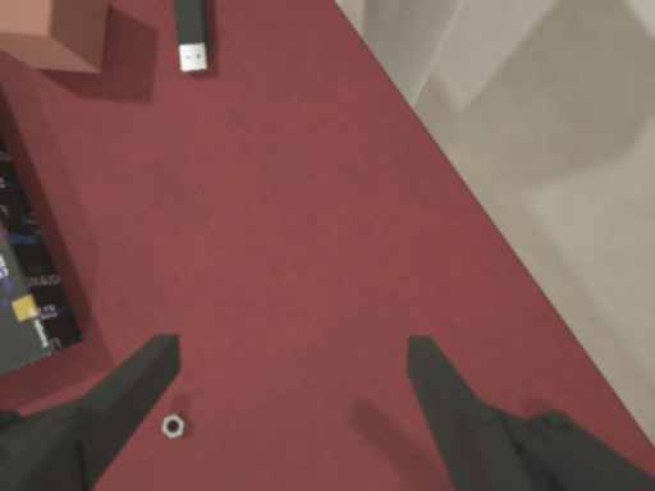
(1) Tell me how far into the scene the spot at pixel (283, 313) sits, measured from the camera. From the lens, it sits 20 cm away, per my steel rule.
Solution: It's 20 cm, as stated.
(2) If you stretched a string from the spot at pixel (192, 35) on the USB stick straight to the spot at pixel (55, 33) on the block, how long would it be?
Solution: I get 5.9 cm.
